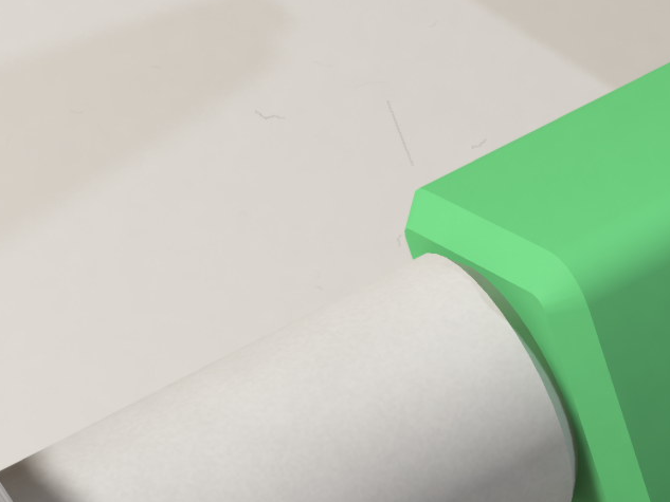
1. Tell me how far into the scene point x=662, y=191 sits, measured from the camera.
Roughly 0.433 m from the viewpoint.
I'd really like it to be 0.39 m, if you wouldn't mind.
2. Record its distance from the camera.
0.433 m or so.
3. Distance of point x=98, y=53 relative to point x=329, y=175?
I get 0.068 m.
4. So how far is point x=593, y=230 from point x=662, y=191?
approx 0.012 m
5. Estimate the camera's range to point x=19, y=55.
The depth is 0.758 m.
